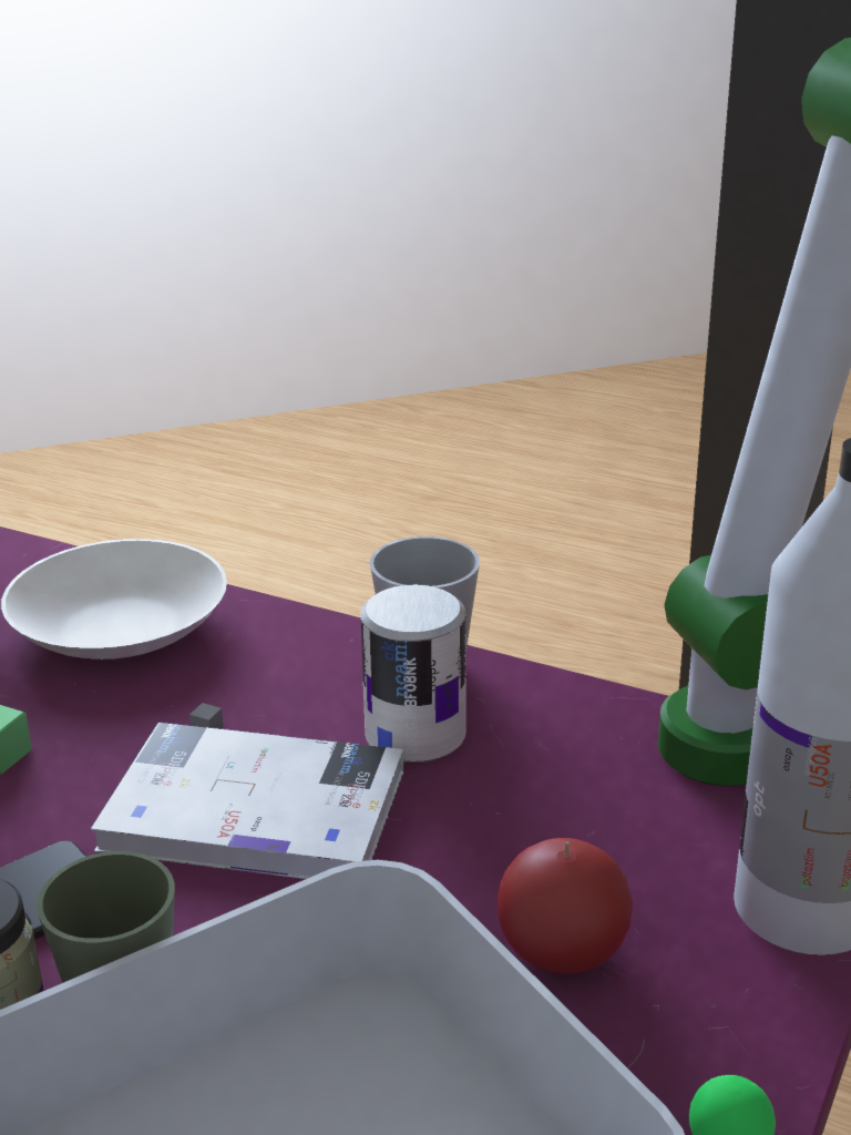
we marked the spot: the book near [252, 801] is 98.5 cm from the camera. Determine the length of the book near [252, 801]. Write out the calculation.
Depth: about 98.5 cm, as given
Edges: (118, 788), (385, 817)
Apparent size = sqrt((385 - 118)^2 + (817 - 788)^2) = 269 px
Focal length: about 1460 px
True size = depth * apparent size / focal length = 98.5 * 269 / 1460 = 18.1 cm
